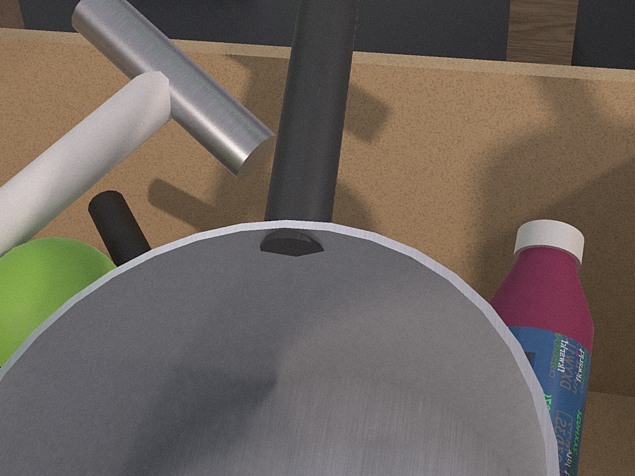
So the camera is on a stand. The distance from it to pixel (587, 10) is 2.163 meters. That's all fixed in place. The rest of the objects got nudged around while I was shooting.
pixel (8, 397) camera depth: 0.231 meters
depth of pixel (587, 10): 2.163 meters
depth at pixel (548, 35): 1.682 meters
